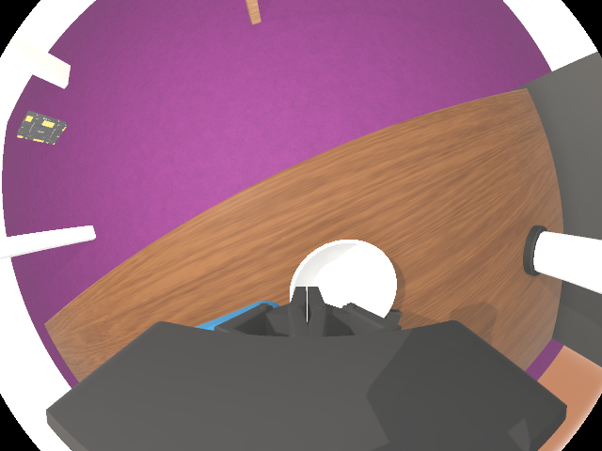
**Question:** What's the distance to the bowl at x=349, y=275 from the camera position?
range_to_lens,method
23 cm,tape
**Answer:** 23 cm.

